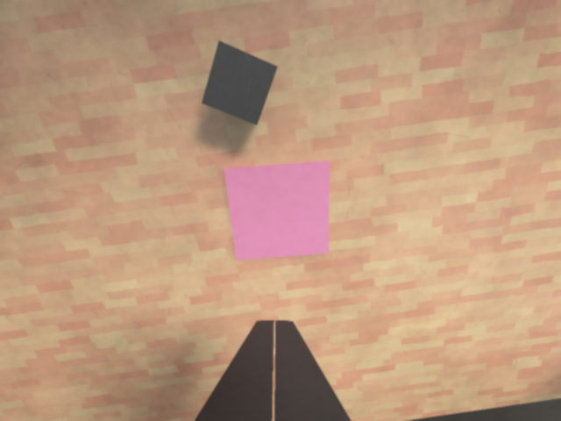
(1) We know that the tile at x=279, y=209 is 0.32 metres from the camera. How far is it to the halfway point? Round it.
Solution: 0.16 metres.
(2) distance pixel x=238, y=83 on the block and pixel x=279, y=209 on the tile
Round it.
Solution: Approx. 0.14 metres.
